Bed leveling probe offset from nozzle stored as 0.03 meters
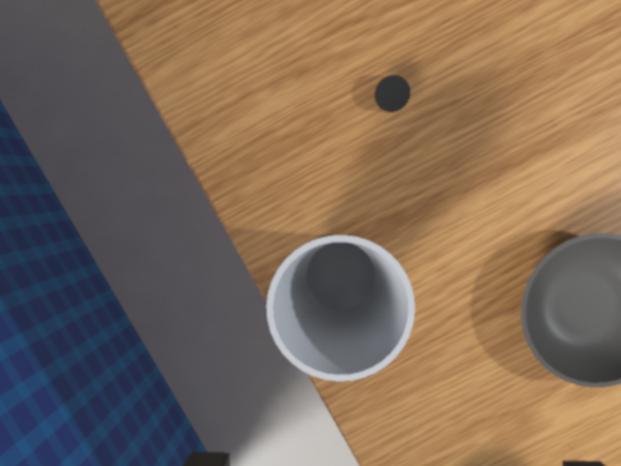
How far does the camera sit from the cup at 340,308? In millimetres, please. 416 millimetres
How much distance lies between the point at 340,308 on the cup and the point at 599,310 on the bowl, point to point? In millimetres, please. 168 millimetres
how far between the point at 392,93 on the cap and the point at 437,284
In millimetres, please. 125 millimetres
